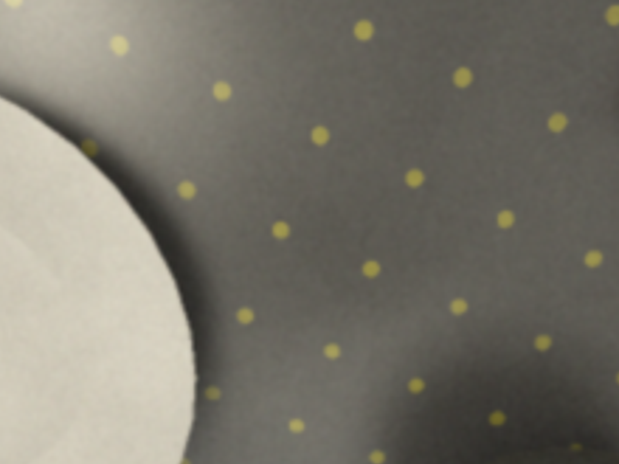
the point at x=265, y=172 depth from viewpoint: 189 mm
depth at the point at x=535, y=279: 191 mm
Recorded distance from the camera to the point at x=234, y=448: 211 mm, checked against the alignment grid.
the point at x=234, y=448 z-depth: 211 mm
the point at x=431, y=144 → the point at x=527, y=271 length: 55 mm
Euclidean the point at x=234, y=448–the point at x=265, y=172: 107 mm
